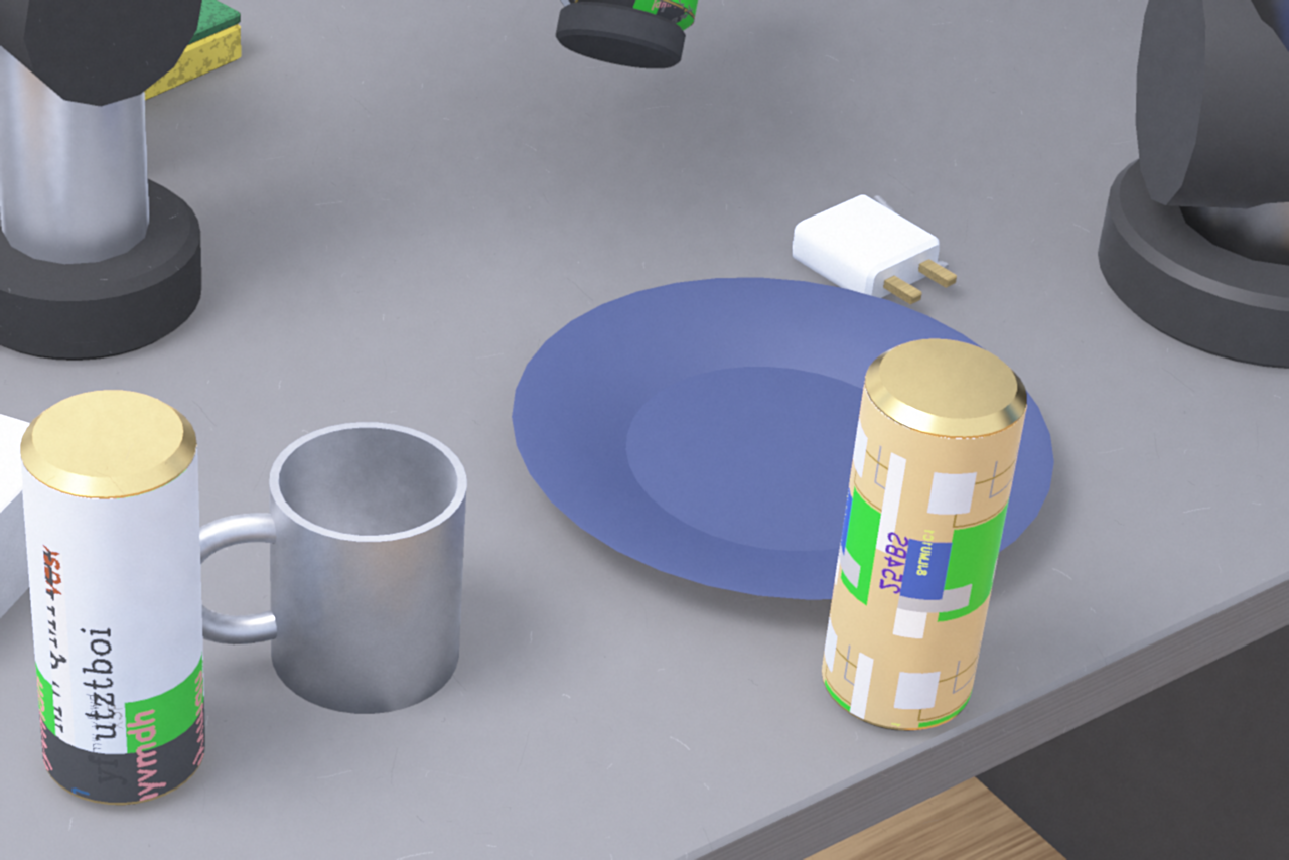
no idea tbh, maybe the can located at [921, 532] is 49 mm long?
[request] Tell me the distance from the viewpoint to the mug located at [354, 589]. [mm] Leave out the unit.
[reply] 898
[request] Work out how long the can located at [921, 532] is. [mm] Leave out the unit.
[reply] 139
